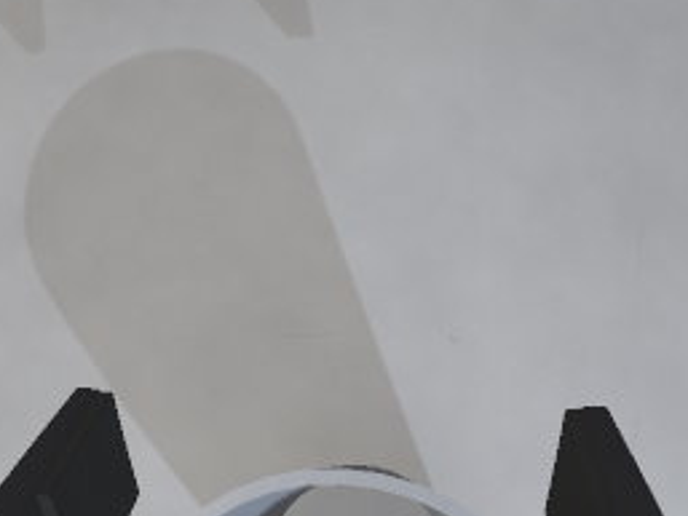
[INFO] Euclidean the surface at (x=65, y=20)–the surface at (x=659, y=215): 22 cm
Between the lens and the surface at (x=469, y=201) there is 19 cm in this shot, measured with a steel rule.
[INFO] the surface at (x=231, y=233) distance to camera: 19 cm
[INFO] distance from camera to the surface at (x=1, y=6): 21 cm
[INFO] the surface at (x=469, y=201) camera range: 19 cm
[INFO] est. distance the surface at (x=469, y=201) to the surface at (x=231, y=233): 7 cm
